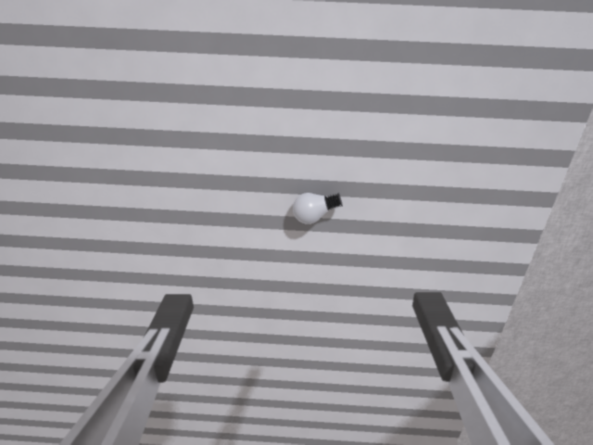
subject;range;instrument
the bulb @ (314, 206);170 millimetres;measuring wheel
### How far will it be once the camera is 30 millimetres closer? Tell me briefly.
Going by the figure you gave, it's 140 millimetres.

